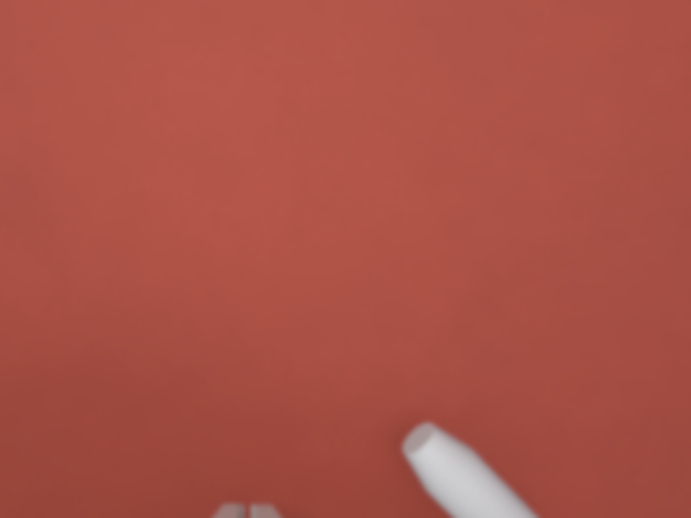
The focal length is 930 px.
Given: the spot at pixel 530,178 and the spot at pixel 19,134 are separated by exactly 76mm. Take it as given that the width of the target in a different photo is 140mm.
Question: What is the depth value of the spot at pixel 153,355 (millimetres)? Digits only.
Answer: 144

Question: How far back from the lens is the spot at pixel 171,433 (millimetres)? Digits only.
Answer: 148

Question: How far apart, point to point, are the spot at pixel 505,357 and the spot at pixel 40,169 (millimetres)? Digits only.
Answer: 77

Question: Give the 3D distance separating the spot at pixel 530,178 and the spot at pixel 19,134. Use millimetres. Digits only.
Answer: 76

